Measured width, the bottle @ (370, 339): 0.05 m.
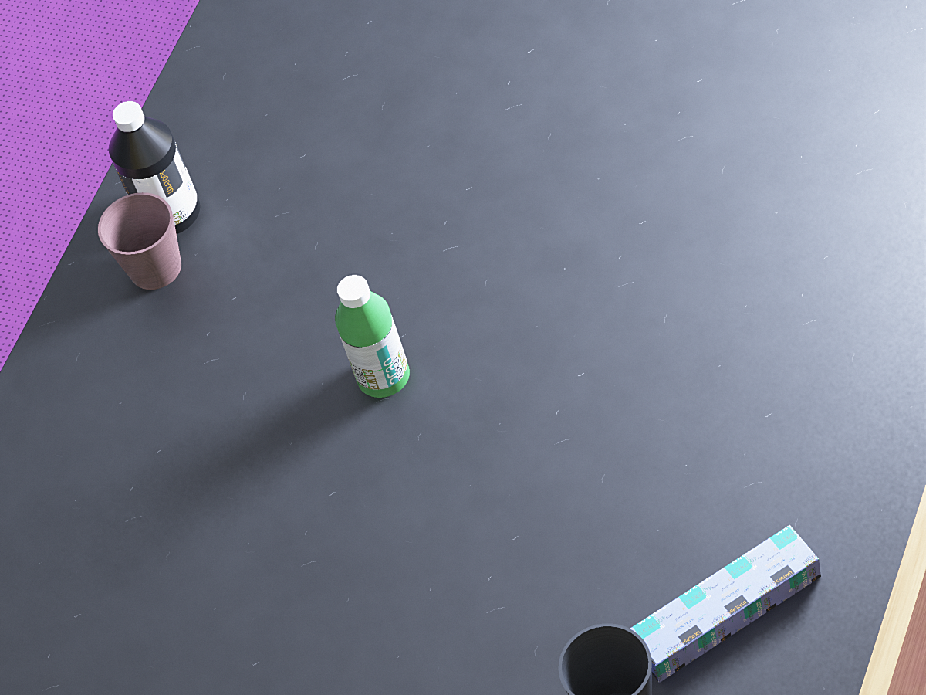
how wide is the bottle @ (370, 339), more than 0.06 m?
no
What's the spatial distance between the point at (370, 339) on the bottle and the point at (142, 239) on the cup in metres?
A straight line from the point at (370, 339) on the bottle to the point at (142, 239) on the cup would be 0.33 m long.
